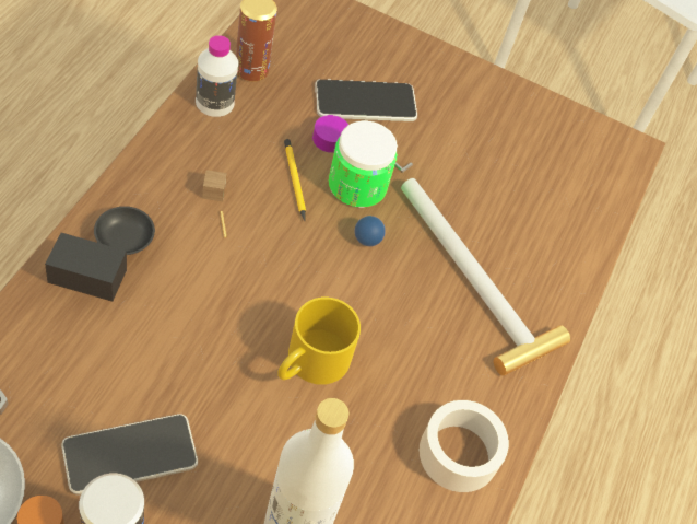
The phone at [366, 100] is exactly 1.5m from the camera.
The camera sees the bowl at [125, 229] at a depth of 1.32m.
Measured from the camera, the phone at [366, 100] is 1.5m away.
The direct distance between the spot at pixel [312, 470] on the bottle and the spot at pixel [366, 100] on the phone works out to 0.68m.
